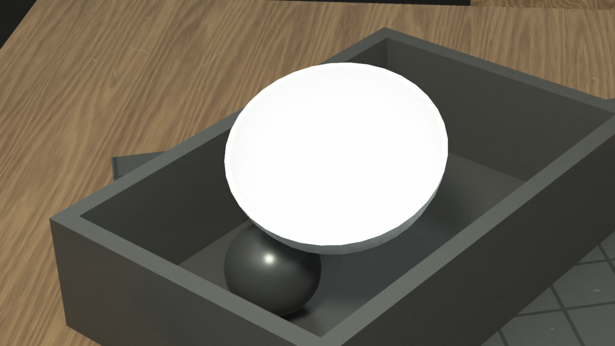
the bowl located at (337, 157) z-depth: 0.836 m
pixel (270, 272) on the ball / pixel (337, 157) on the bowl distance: 0.086 m
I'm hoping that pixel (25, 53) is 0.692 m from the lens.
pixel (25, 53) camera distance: 1.14 m
